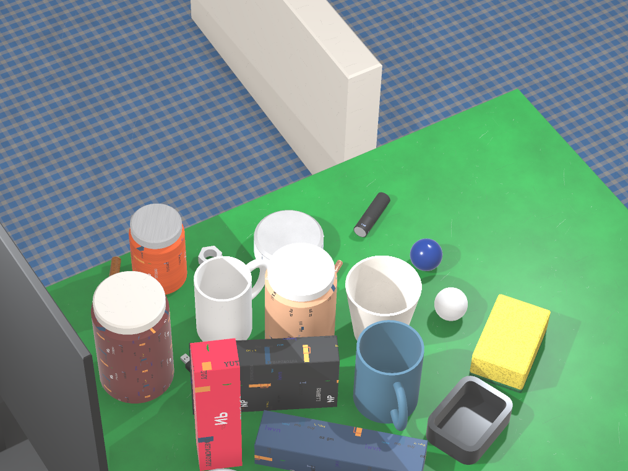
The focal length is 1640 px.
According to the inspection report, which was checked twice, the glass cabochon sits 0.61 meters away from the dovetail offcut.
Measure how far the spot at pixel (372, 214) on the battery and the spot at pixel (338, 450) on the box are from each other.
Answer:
The Euclidean distance from the spot at pixel (372, 214) on the battery to the spot at pixel (338, 450) on the box measures 0.36 meters.
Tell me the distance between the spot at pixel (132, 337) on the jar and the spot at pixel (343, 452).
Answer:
The distance from the spot at pixel (132, 337) on the jar to the spot at pixel (343, 452) is 0.26 meters.
